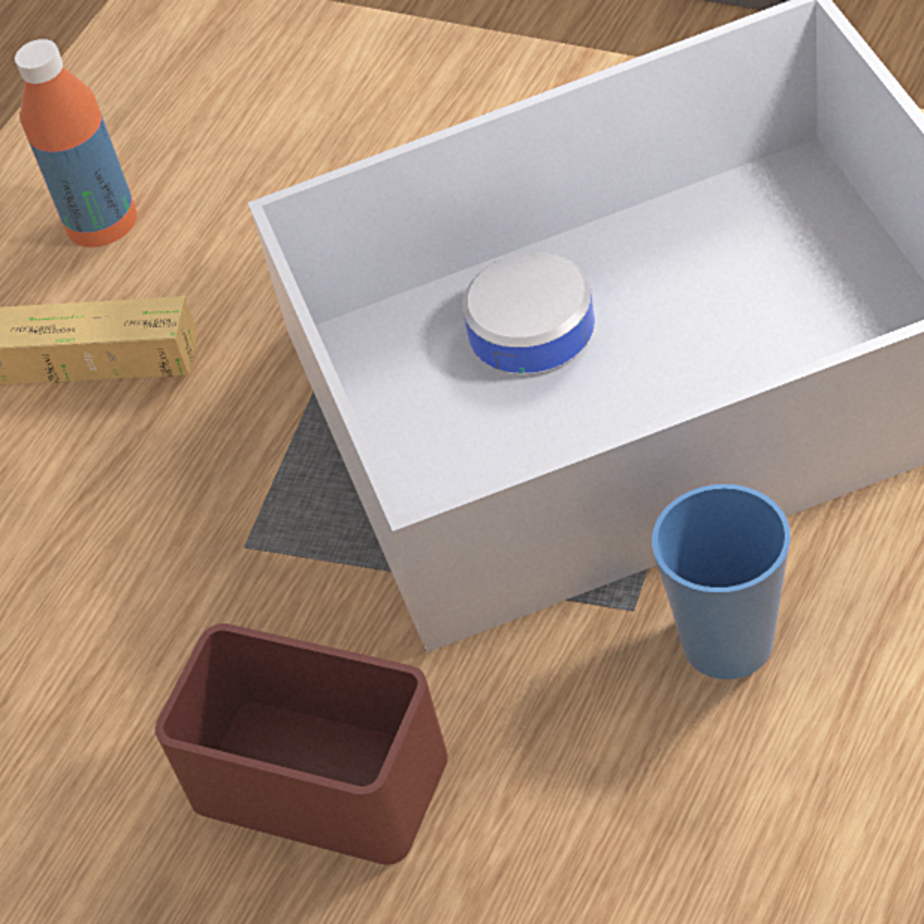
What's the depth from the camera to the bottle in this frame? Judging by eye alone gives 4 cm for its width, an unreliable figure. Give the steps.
True size ≈ 5.4 cm
Opposite edges: (34, 157), (105, 128)
Apparent size = √((105 − 34)² + (157 − 128)²) = 77 px
Focal length ≈ 2010 px
Depth = focal length × true size ÷ apparent size = 2010 × 5.4 ÷ 77 = 141.0 cm
